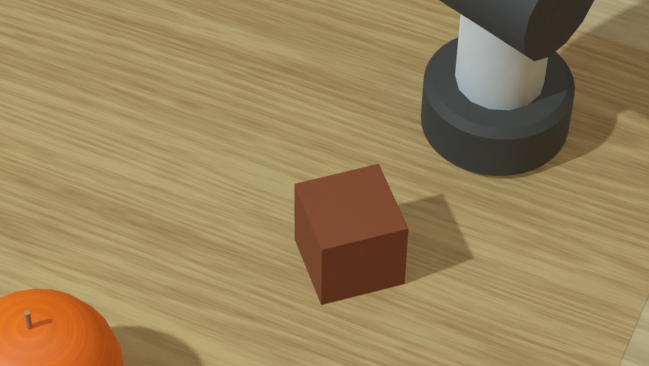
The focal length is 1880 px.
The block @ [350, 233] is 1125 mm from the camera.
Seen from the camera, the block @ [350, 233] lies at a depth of 1125 mm.
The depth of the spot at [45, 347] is 1027 mm.
